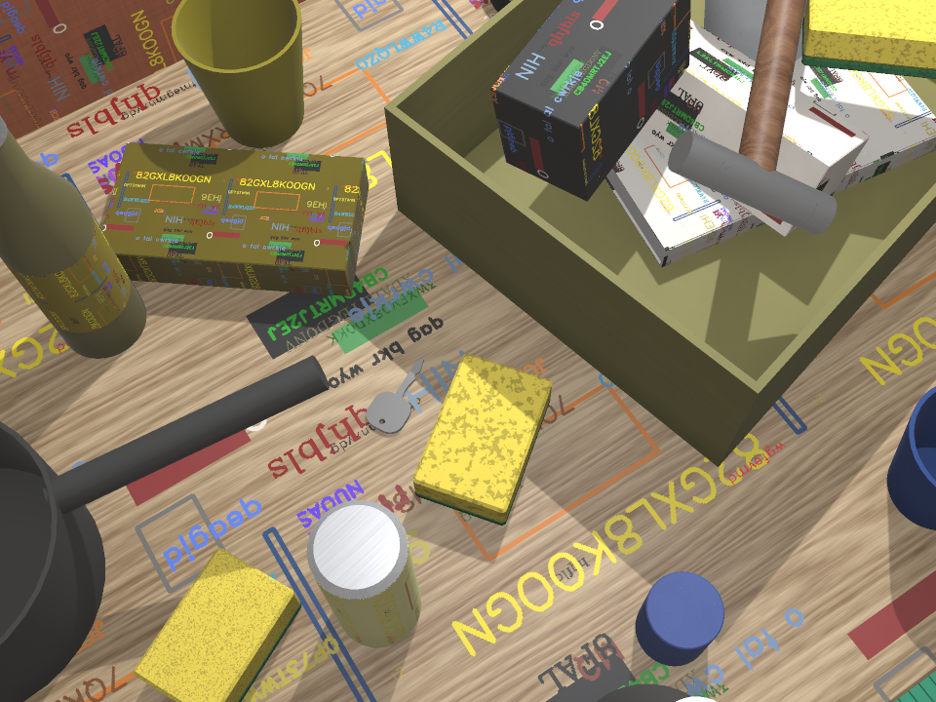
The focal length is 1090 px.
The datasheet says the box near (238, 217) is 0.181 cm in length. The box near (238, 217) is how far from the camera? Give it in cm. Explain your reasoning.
0.181 cm can't be right, so I'll go by the picture.
Real size ≈ 18.1 cm
Edges: (108, 209), (362, 227)
Size in pixels = sqrt((362 - 108)^2 + (227 - 209)^2) = 255 px
Depth = focal length * real size / size in pixels = 1090 * 18.1 / 255 = 77.4 cm
